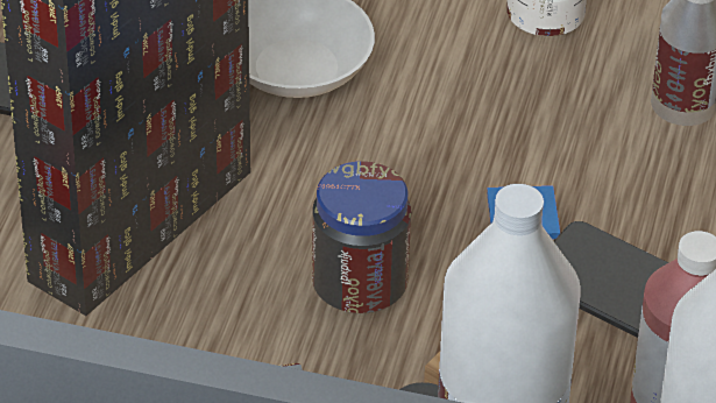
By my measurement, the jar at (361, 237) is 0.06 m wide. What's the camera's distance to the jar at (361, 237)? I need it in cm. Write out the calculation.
Physical span = 6.0 cm (your figure)
Opposite edges: (312, 237), (409, 237)
Span in pixels = 409 - 312 = 97 px
Focal length ≈ 2750 px
Depth = focal length · physical span / span in pixels = 2750 · 6.0 / 97 = 170.1 cm
